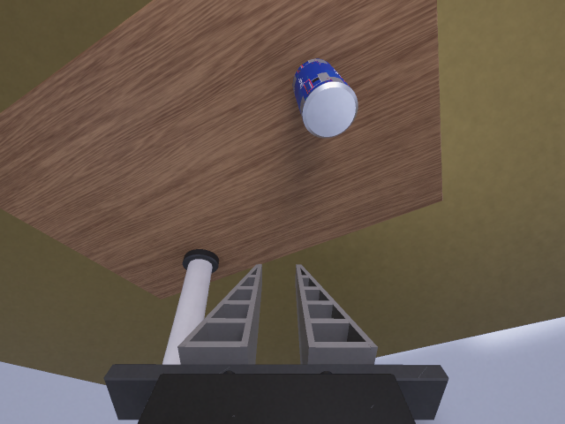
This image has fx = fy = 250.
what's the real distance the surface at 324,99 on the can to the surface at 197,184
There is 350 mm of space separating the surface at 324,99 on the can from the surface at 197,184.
350 mm.

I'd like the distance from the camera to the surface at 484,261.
Approx. 2535 mm.

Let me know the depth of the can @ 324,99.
Approx. 314 mm.

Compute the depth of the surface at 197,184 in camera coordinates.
Approx. 552 mm.

